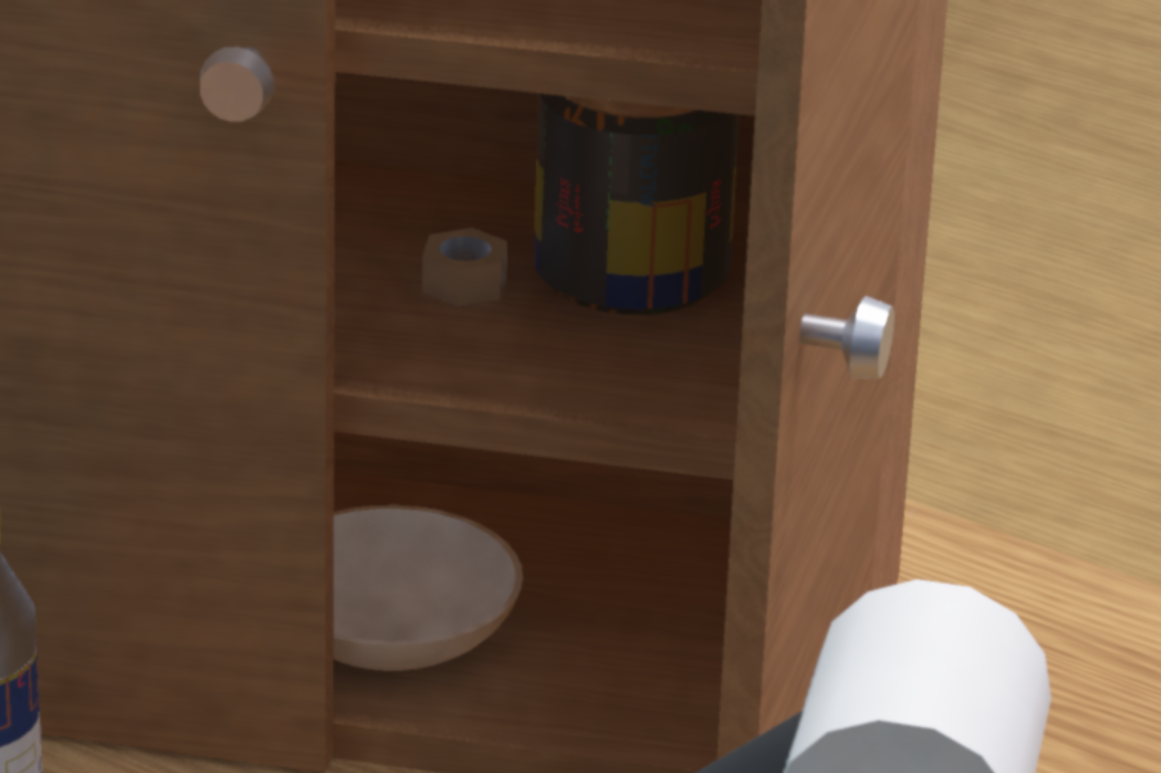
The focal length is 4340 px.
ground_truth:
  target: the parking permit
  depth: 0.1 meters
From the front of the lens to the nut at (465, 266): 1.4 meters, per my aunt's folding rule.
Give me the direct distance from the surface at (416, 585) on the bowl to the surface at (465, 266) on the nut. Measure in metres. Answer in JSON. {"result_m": 0.14}
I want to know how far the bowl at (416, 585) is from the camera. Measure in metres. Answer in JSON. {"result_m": 1.49}
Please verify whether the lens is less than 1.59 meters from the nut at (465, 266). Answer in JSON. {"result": true}
